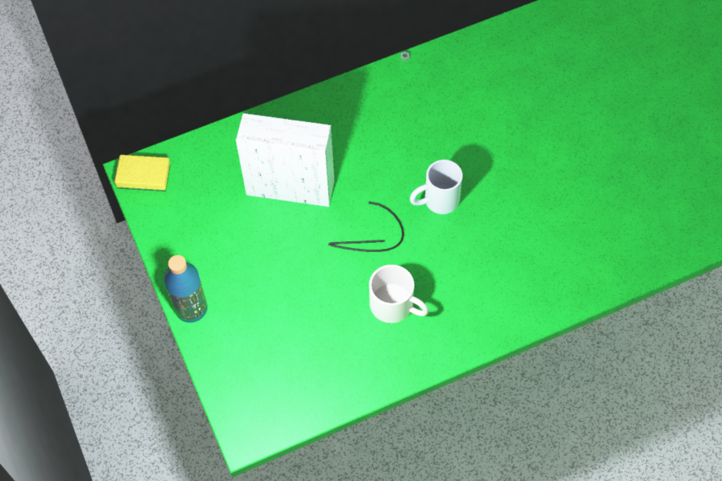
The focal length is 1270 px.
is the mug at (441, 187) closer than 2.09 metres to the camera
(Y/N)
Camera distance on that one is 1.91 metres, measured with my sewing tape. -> Y
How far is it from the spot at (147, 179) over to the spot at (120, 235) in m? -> around 0.72 metres
